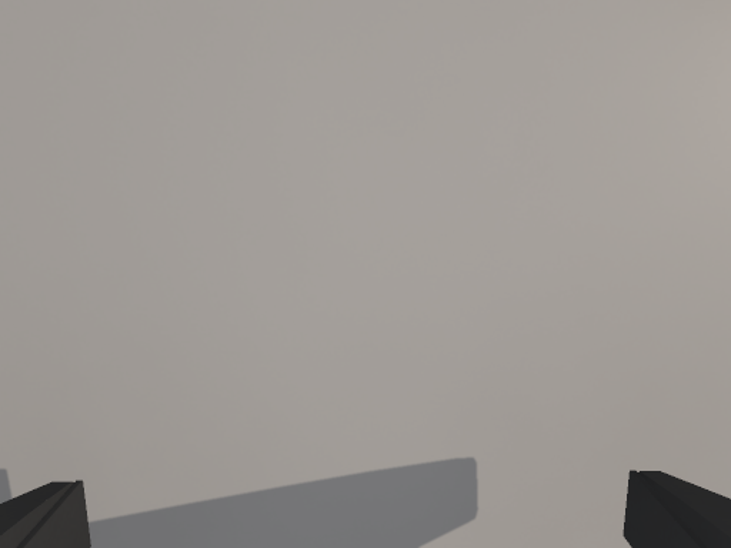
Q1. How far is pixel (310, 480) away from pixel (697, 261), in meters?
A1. 0.084

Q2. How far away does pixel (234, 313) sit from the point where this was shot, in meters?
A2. 0.096

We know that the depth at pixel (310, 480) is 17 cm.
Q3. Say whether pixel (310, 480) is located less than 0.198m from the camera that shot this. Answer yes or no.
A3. Yes

